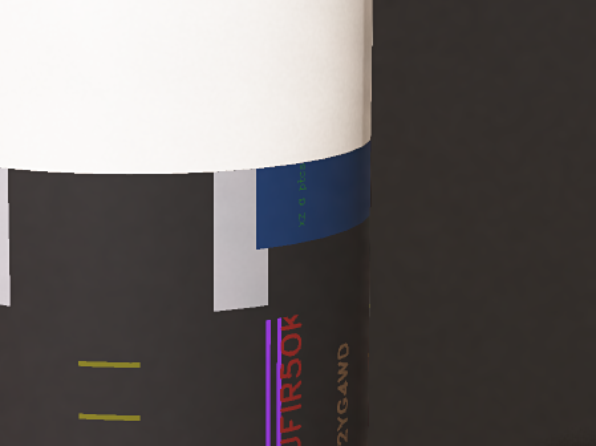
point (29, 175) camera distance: 28.7cm
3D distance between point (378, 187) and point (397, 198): 1cm
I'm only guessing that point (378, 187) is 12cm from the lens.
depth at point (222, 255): 29cm
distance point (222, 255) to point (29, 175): 3.1cm
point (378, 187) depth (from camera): 84cm
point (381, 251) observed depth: 84.5cm
